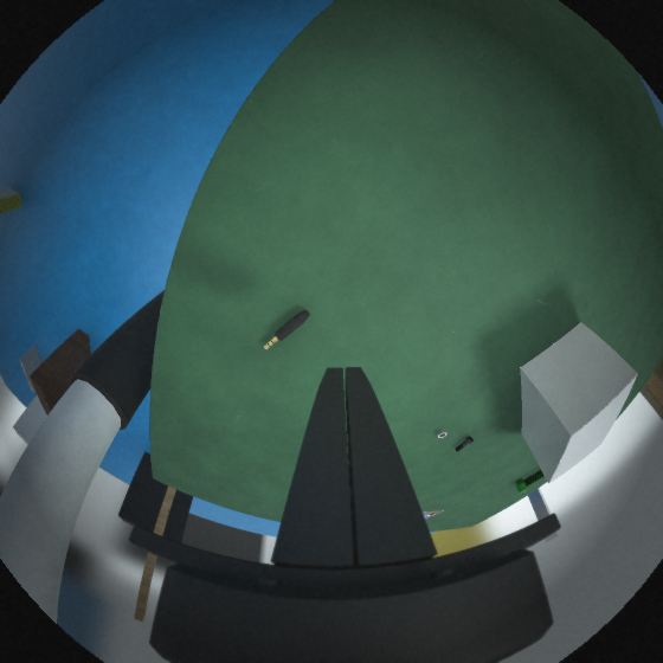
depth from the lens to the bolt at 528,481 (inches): 13.8
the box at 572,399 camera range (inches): 5.1
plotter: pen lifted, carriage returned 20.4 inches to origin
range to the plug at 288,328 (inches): 6
